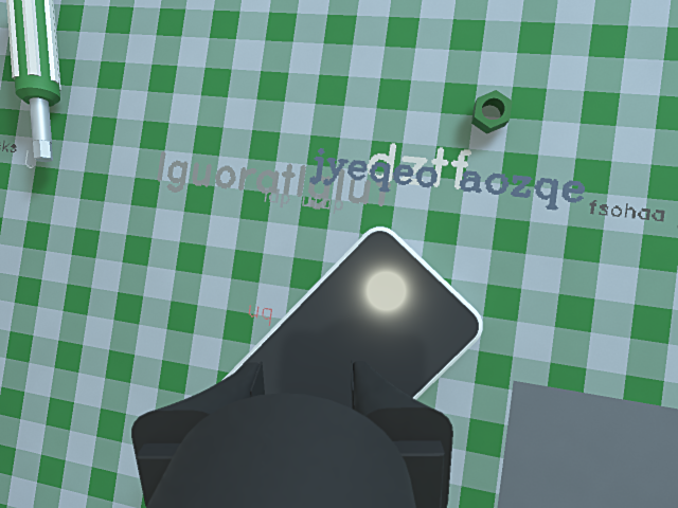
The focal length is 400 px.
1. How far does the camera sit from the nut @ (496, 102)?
Approximately 19.1 centimetres.
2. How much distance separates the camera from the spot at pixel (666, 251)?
Approximately 18.1 centimetres.
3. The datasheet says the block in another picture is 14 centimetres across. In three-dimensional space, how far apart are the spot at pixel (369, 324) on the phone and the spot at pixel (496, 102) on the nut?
Approximately 12.3 centimetres.
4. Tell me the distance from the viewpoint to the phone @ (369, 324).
Approximately 19.2 centimetres.
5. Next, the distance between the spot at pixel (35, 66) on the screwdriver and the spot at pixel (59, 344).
Approximately 15.4 centimetres.
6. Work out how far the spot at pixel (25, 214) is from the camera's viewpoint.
Approximately 23.3 centimetres.
